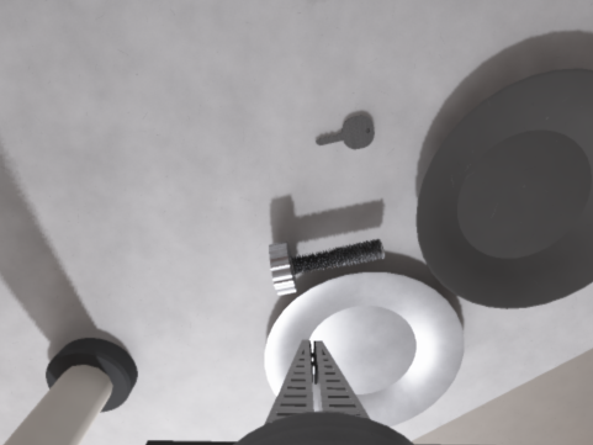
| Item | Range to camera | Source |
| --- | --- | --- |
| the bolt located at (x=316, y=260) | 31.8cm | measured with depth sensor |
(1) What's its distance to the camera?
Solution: 31.8cm
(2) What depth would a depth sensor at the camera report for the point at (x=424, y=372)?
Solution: ~40.4cm
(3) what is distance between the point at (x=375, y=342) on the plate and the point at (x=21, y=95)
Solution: ~46cm
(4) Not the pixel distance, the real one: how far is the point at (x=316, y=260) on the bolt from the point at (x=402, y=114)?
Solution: ~16.9cm
